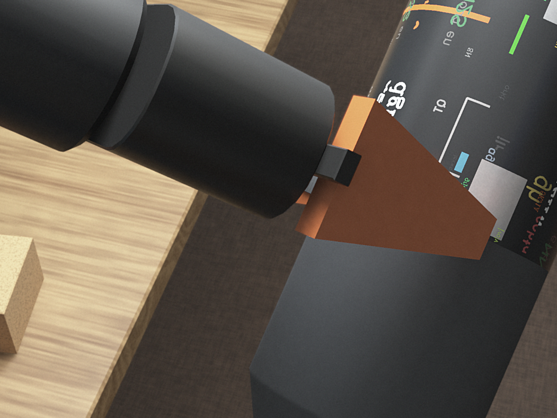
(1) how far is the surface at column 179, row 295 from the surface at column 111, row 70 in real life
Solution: Around 1429 millimetres
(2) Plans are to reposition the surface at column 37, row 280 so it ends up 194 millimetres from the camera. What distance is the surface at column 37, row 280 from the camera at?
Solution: Around 728 millimetres
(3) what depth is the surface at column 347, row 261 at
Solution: Around 373 millimetres
